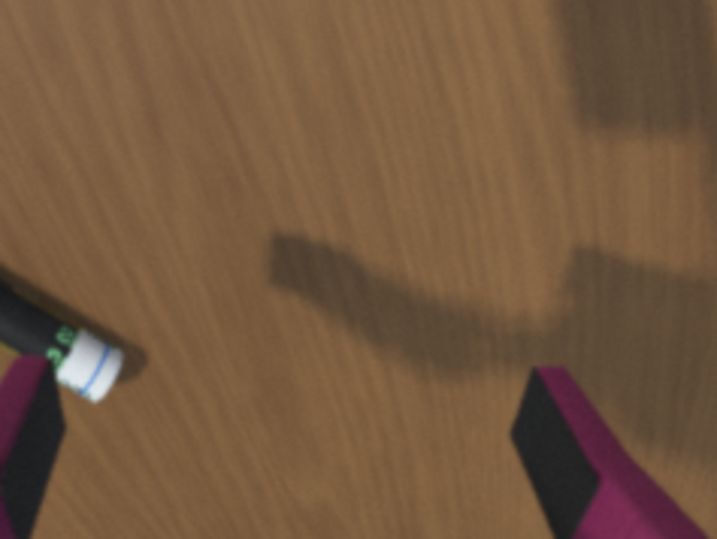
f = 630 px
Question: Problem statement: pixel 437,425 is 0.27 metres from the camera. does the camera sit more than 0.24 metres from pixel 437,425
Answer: yes

